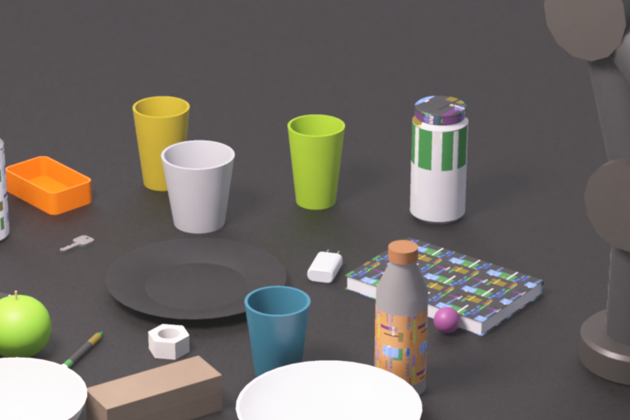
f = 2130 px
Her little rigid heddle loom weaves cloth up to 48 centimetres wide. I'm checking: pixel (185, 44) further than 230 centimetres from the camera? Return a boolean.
True

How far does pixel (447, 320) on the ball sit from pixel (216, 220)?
About 37 centimetres.

